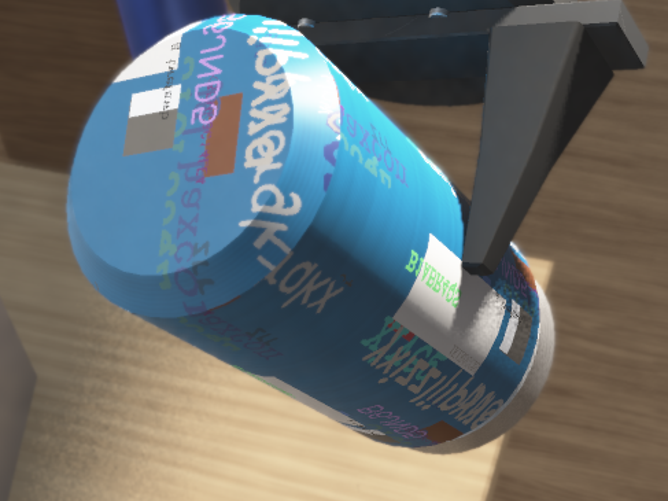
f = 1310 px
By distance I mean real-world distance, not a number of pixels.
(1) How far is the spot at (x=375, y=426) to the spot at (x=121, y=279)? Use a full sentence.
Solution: The Euclidean distance from the spot at (x=375, y=426) to the spot at (x=121, y=279) measures 3.4 in.
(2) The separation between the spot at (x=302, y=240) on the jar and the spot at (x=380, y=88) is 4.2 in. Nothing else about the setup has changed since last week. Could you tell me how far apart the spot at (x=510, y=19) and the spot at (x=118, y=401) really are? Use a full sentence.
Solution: As the crow flies, the spot at (x=510, y=19) to the spot at (x=118, y=401) is 17.5 in.
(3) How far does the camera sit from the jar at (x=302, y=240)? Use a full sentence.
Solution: The distance between the lens and the jar at (x=302, y=240) is 8.3 in.
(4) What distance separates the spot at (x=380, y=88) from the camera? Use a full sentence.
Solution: Measured from the camera, the spot at (x=380, y=88) is 12.2 in away.
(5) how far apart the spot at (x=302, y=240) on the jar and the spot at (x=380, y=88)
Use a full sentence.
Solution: Taking depth into account, the spot at (x=302, y=240) on the jar and the spot at (x=380, y=88) are 4.2 in apart.
